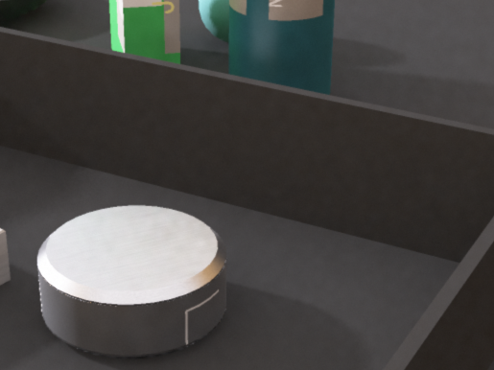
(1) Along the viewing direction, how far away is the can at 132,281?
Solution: Estimated at 51.7 centimeters.
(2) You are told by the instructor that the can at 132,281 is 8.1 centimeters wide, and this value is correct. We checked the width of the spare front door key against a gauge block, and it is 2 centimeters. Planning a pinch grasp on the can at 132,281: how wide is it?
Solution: I'll go with the given 8.1 centimeters.
